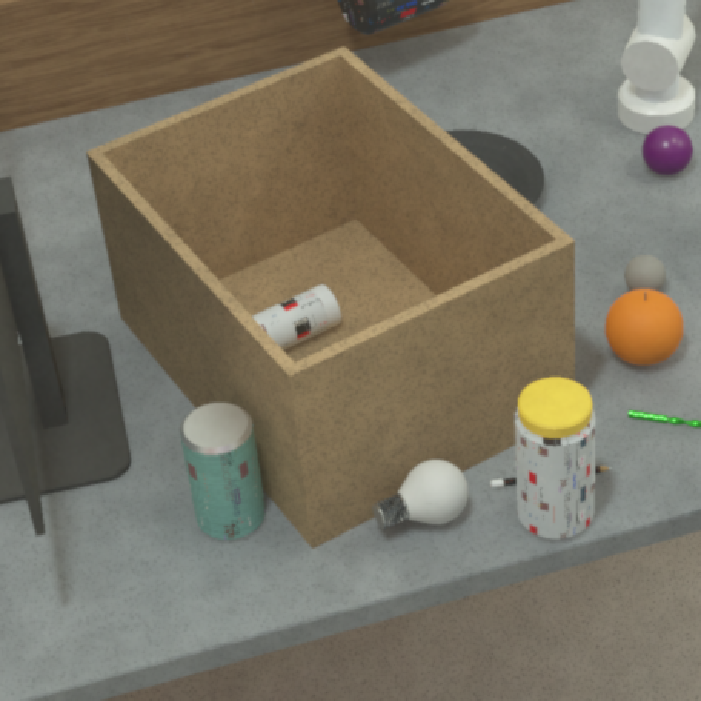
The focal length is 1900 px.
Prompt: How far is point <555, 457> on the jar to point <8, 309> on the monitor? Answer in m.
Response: 0.52m

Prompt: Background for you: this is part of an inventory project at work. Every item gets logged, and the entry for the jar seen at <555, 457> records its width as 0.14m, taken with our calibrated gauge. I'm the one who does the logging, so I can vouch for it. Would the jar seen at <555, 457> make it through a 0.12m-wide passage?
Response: Nope

